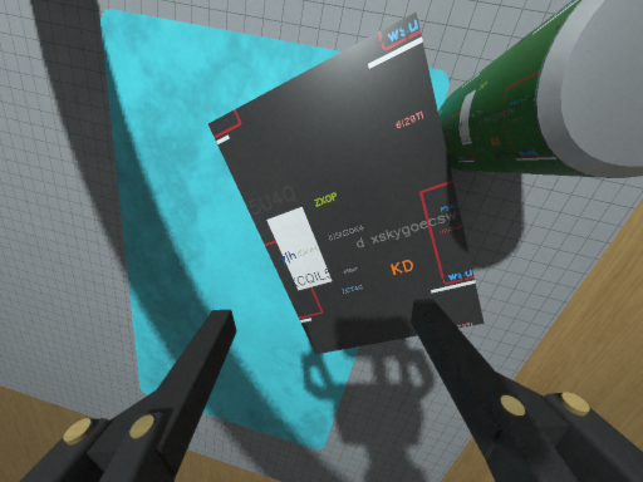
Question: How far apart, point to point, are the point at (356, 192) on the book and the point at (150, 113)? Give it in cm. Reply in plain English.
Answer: It comes to 21.4 centimetres.

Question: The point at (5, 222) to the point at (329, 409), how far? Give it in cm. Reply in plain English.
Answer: It comes to 49.5 centimetres.

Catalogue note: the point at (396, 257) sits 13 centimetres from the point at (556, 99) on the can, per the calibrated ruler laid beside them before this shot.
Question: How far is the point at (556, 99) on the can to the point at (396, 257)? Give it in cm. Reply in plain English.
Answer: No need to estimate: it's 13 centimetres.

